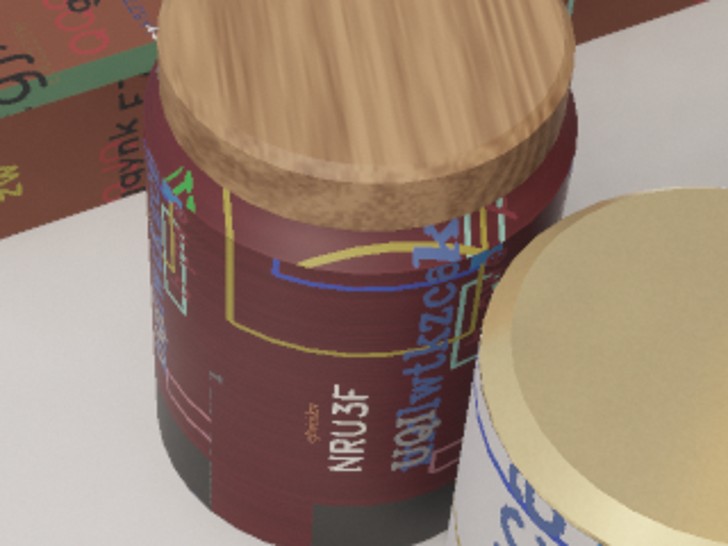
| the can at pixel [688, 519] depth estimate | 0.255m |
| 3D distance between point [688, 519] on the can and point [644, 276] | 0.043m |
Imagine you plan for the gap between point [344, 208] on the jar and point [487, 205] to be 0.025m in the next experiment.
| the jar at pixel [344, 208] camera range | 0.298m |
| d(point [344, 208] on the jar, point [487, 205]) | 0.026m |
